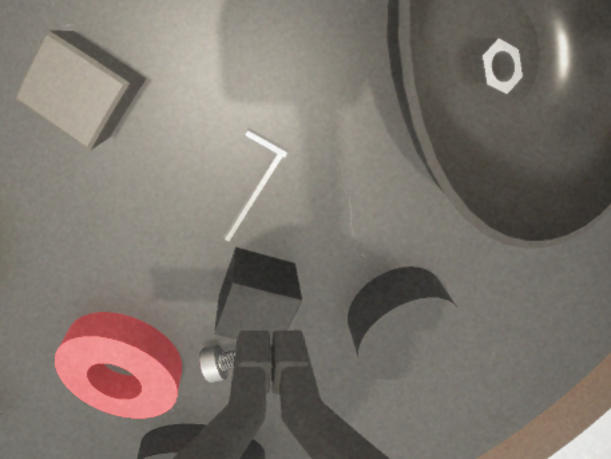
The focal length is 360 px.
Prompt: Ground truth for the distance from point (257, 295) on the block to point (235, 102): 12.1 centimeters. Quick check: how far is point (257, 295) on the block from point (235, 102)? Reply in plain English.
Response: The stated value is 12.1 centimeters.

